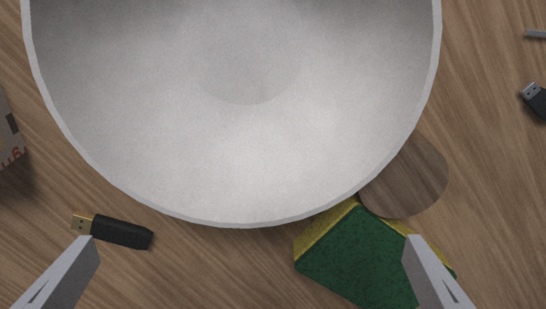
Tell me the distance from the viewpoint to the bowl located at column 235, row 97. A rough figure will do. 7 inches
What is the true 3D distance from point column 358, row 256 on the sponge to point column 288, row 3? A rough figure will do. 6 inches
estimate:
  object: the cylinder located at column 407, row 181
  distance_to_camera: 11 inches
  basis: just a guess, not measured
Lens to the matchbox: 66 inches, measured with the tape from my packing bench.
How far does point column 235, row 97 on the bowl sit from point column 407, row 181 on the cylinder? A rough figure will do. 4 inches
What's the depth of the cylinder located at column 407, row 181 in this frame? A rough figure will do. 7 inches
